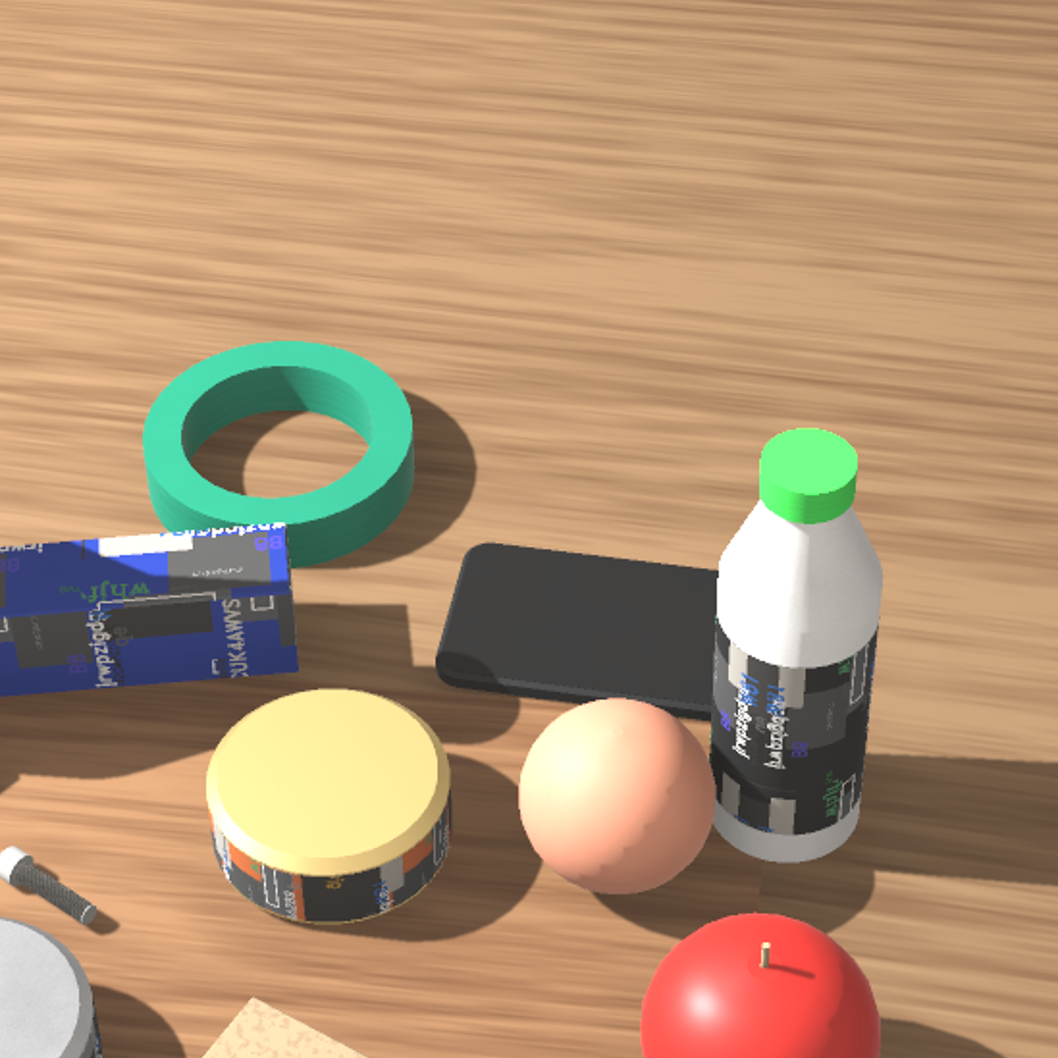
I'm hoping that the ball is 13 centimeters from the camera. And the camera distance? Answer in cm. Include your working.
Physical size: about 6.4 cm
Opposite edges: (548, 727), (685, 865)
Size in pixels = sqrt((685 - 548)^2 + (865 - 727)^2) = 194 px
Focal length: about 3060 px
Distance from the camera = focal length * physical size / size in pixels = 3060 * 6.4 / 194 = 100.9 cm
